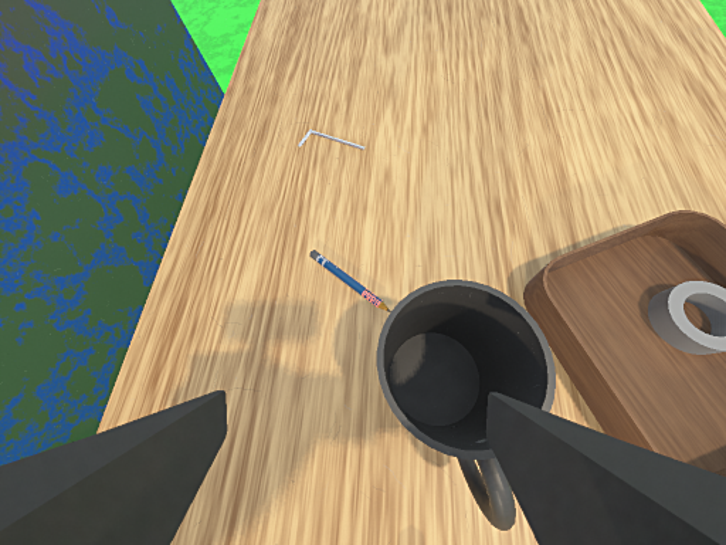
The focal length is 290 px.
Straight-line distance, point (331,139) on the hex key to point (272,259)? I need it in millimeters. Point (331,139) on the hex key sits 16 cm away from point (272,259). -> 160 mm
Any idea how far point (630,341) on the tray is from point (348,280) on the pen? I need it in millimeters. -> 221 mm
